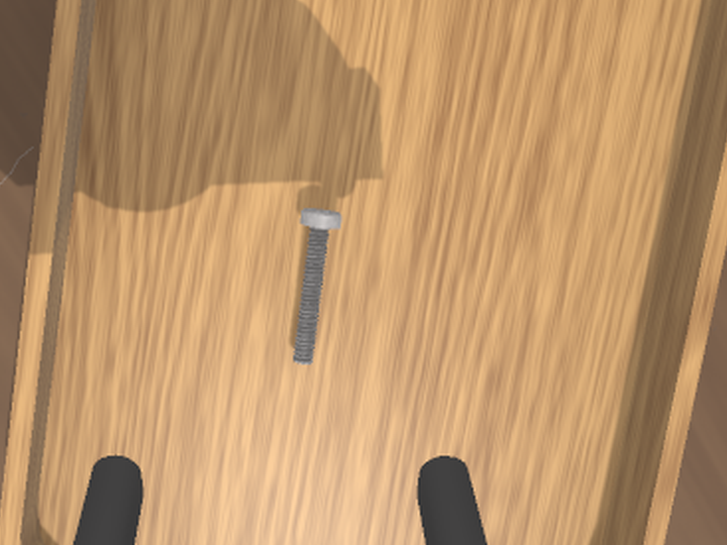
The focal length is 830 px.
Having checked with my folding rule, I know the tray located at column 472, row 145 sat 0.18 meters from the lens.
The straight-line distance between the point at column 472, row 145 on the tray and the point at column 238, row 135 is 0.05 meters.
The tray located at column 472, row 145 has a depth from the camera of 0.18 meters.
